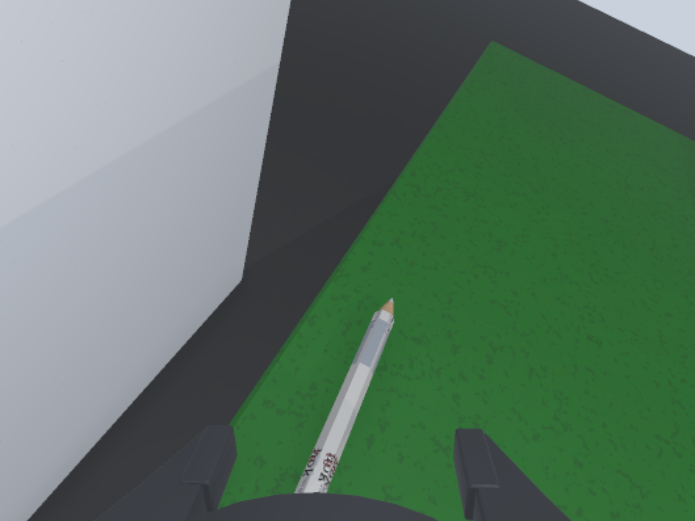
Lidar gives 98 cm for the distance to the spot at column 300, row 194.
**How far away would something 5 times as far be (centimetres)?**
490

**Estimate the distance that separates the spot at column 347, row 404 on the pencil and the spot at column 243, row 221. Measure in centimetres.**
55.5

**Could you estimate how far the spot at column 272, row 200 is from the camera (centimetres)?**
94.7

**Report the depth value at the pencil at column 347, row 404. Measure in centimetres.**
13.4

